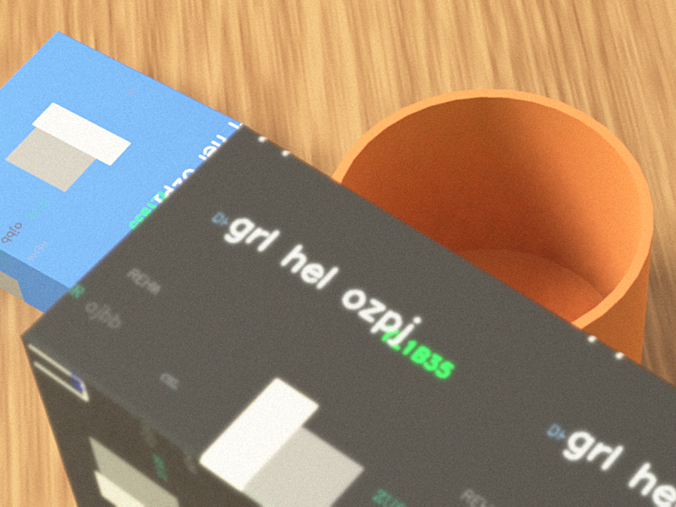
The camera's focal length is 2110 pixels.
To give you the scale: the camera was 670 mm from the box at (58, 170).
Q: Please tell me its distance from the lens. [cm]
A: 67 centimetres
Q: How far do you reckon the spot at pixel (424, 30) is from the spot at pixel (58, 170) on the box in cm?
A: 14.3 centimetres
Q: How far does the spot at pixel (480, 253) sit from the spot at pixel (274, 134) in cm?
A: 8.7 centimetres
